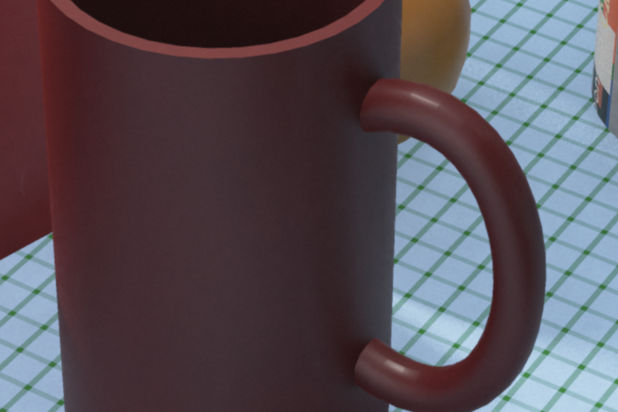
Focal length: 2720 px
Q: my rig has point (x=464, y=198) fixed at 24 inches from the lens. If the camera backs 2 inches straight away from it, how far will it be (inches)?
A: 26
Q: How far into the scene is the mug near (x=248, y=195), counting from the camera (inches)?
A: 18.9
